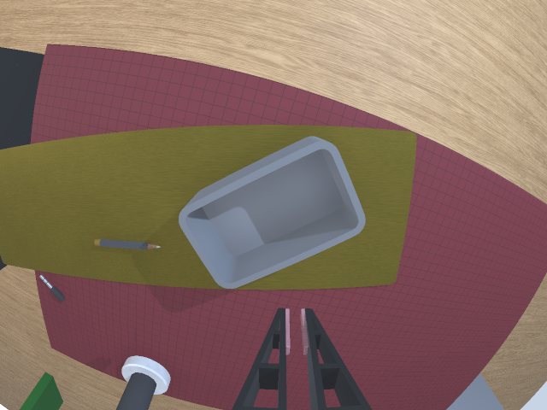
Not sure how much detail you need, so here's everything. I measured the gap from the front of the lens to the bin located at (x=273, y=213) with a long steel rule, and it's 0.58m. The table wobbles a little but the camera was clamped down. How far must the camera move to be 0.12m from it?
0.46m

